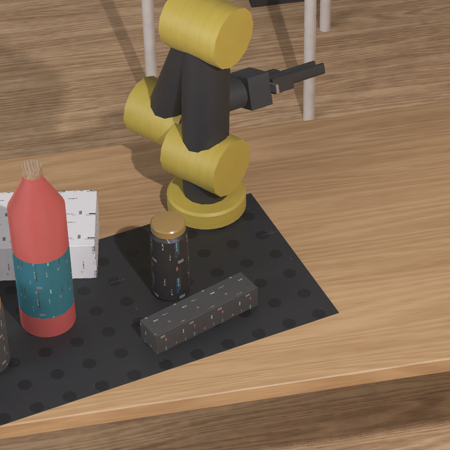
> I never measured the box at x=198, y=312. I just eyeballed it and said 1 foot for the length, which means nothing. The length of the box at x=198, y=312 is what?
about 0.7 feet
